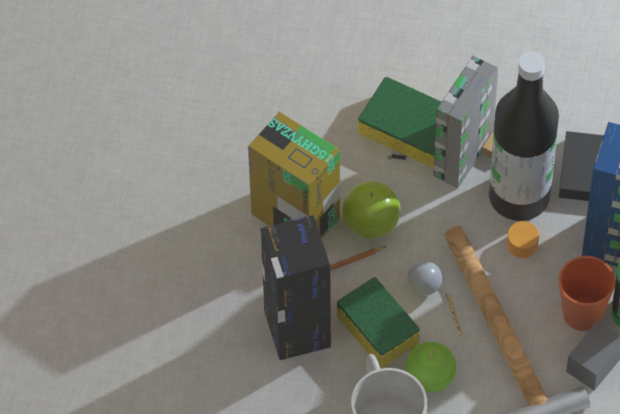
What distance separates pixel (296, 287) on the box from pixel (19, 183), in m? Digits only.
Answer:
0.46
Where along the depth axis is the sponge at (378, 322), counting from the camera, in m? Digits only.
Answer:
3.77
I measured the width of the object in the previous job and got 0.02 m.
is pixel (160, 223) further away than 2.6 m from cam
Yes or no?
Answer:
Yes.
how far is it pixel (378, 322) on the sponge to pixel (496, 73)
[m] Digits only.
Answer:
0.34
